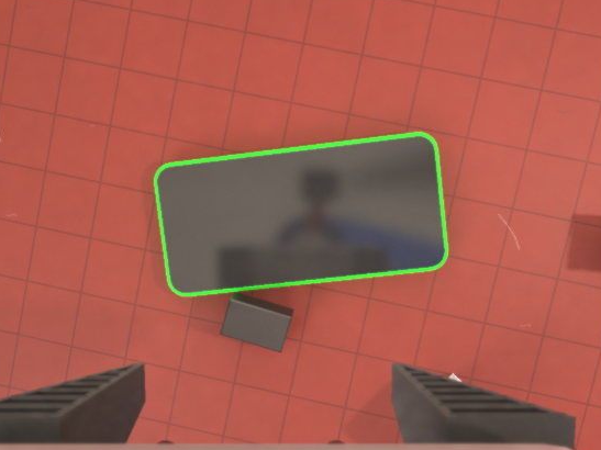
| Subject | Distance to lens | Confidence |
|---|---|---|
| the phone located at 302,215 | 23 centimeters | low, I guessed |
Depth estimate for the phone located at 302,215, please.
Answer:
About 22.7 centimeters
